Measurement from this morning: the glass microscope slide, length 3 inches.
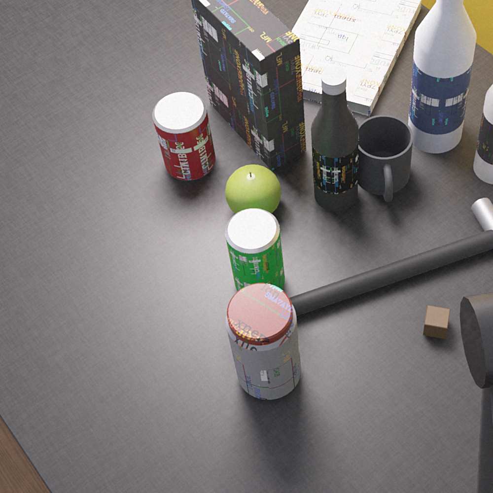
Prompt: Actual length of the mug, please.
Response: 4.7 inches.

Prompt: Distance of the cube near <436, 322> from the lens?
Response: 44.2 inches.

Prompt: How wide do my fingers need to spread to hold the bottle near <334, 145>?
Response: 2.3 inches.

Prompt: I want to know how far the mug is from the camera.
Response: 51 inches.

